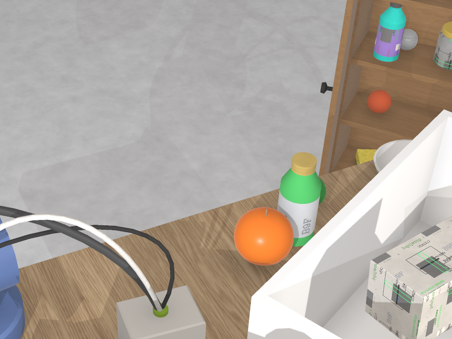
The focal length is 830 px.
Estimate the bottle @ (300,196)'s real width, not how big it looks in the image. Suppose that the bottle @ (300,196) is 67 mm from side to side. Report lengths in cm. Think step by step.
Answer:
True size = 6.7 cm (from the question)
Answer: 6.7 cm
